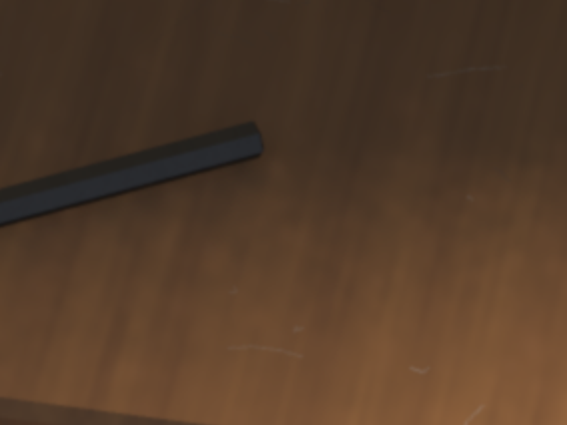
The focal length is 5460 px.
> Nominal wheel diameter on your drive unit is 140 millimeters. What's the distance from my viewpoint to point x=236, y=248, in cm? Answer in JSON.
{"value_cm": 78.3}
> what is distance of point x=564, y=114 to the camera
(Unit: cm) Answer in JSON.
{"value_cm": 80.3}
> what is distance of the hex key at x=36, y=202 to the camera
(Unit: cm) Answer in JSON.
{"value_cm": 78.4}
